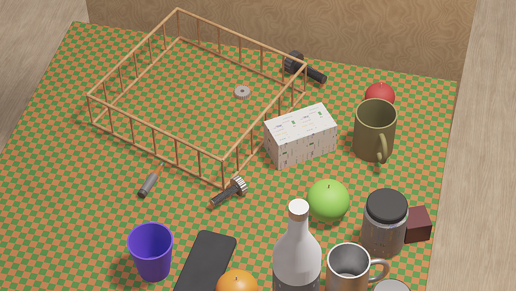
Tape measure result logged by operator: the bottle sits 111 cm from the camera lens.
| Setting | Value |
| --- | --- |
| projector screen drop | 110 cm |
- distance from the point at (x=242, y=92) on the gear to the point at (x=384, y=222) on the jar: 36 cm.
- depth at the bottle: 111 cm.
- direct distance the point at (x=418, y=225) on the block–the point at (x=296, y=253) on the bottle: 25 cm.
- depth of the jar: 124 cm.
